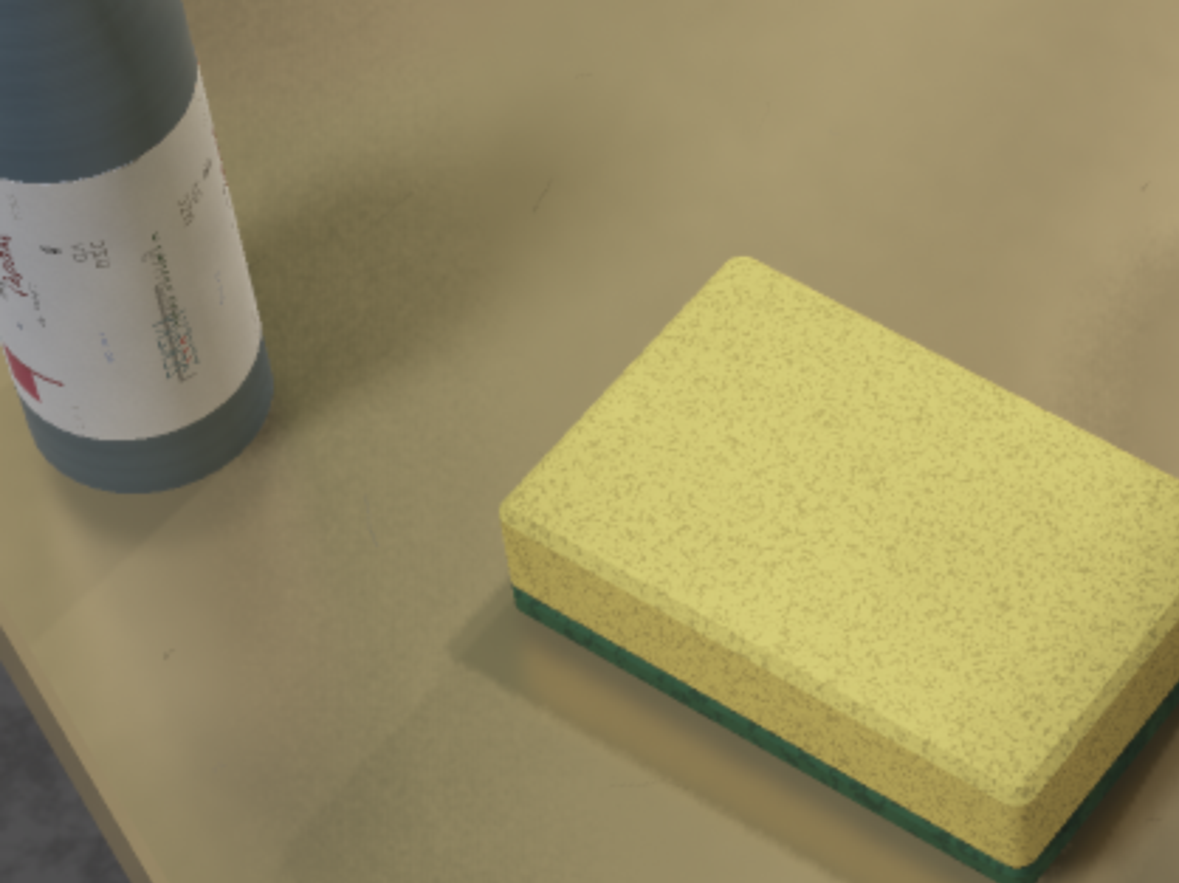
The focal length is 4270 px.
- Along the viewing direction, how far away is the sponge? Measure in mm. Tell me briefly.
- 690 millimeters.
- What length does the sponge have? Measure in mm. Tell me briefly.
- Looks like 108 millimeters.
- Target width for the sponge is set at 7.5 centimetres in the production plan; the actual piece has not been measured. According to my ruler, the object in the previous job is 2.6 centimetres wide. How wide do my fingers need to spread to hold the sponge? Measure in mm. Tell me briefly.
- I'd estimate 72 millimeters.
